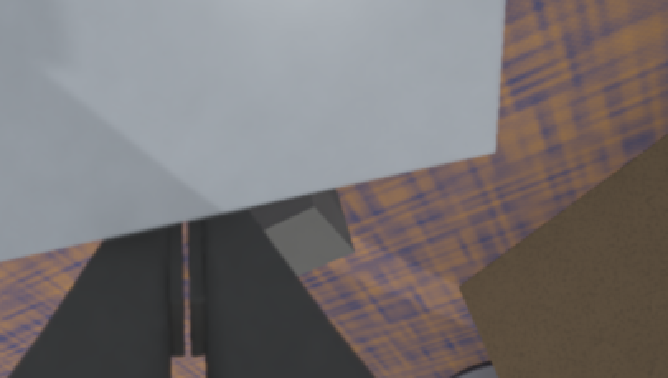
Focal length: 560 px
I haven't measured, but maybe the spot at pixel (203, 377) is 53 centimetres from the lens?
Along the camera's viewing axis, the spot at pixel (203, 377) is 31.2 centimetres out.
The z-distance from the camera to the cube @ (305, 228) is 18.9 centimetres.
